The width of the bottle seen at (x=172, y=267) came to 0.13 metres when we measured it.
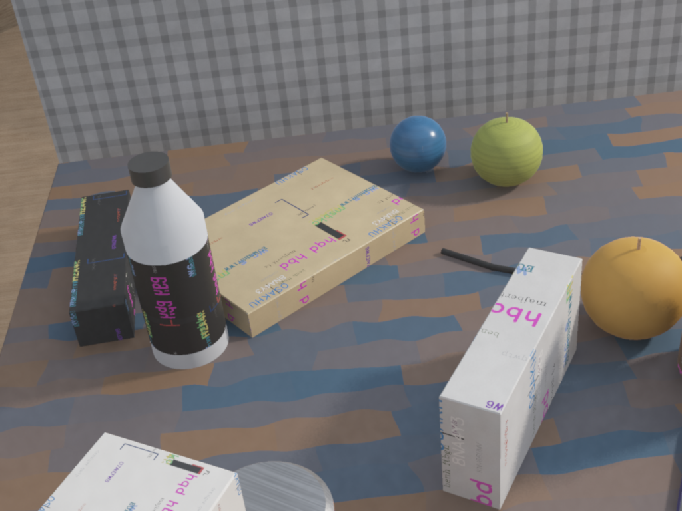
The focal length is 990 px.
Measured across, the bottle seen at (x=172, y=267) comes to 0.13 metres.
